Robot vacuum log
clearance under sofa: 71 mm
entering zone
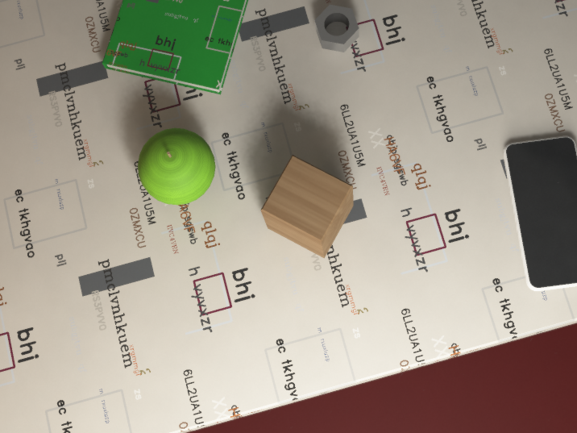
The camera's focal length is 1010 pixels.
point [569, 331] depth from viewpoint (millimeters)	1635
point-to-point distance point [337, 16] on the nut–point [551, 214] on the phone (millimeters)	282
